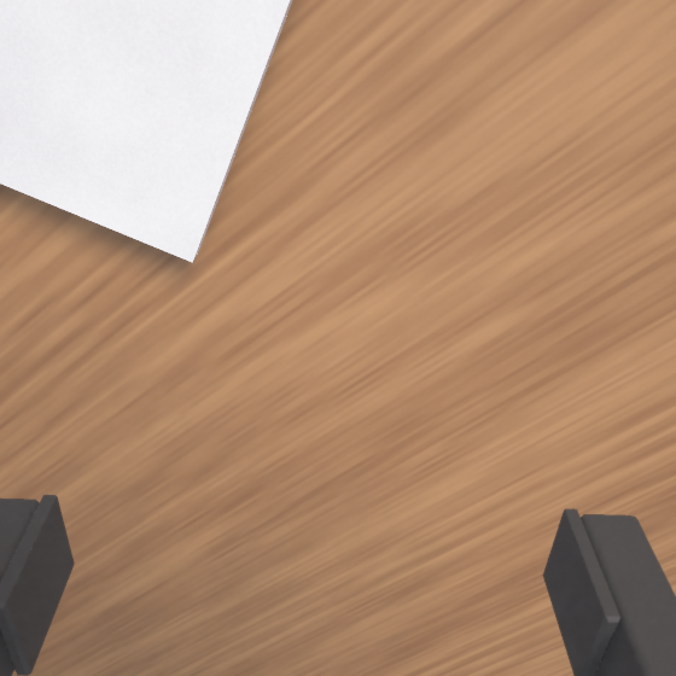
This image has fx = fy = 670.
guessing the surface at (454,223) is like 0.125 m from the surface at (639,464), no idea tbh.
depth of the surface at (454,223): 0.168 m
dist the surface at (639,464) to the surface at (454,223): 0.098 m
